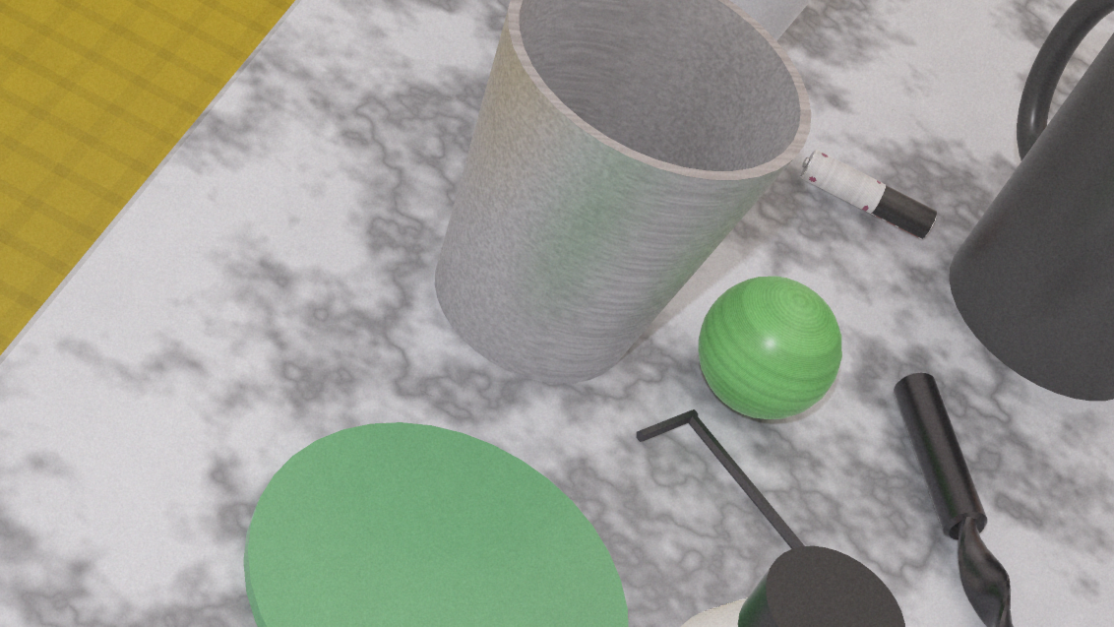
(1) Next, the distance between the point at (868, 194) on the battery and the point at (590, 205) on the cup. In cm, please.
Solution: Estimated: 18.2 centimeters.
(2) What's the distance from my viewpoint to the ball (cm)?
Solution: 57.3 centimeters.
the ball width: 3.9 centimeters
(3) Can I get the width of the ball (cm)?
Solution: 3.9 centimeters wide.
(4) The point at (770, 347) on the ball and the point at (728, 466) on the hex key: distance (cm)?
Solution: 3.5 centimeters
